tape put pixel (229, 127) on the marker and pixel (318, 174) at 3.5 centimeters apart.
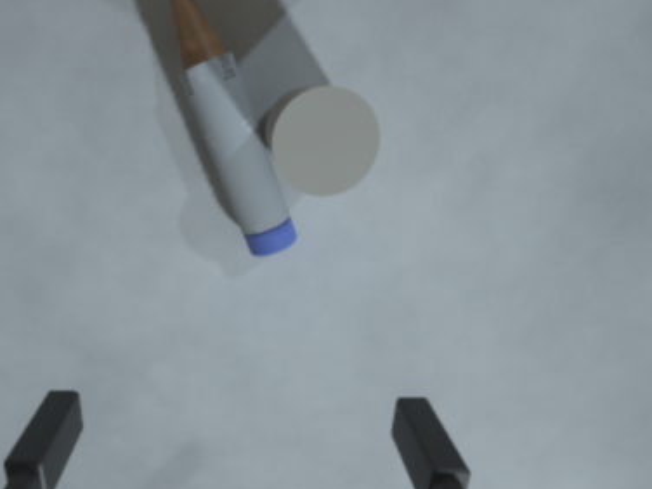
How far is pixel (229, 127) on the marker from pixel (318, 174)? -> 3.5 centimeters
